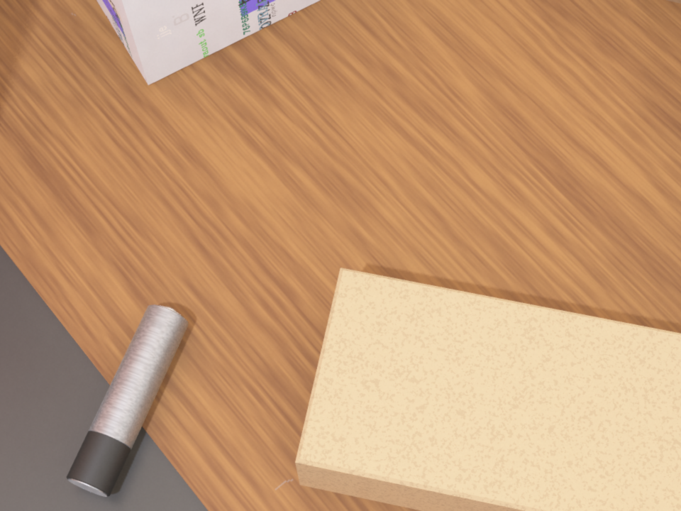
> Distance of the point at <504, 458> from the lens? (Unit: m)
Estimated at 0.238 m.
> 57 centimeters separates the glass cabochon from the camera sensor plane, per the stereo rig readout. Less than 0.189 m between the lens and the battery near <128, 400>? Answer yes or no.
no
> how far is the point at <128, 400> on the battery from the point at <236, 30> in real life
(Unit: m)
It comes to 0.104 m.
